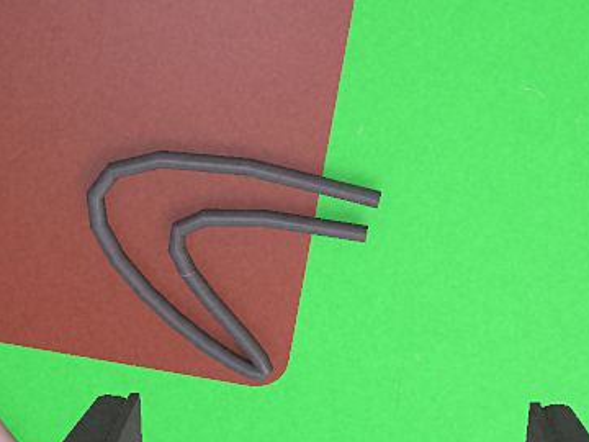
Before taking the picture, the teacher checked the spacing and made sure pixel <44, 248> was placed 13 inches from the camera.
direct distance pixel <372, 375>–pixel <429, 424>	1.3 inches.
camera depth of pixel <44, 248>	13 inches.
